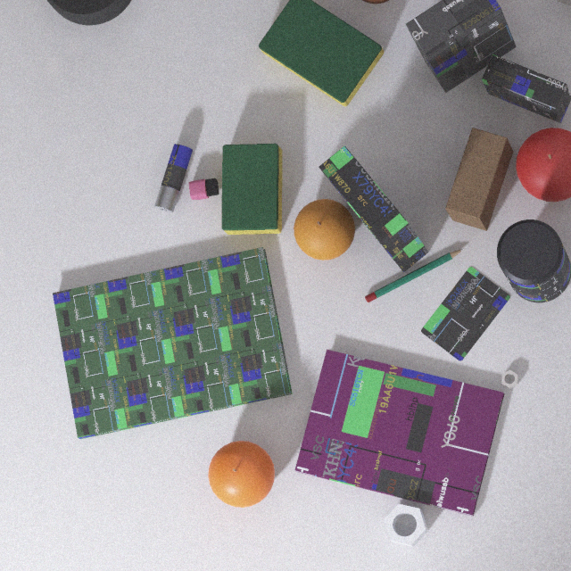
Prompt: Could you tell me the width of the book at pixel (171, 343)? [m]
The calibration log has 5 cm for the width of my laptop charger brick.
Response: Approx. 0.16 m.

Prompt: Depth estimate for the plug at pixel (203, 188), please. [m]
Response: Approx. 3.1 m.

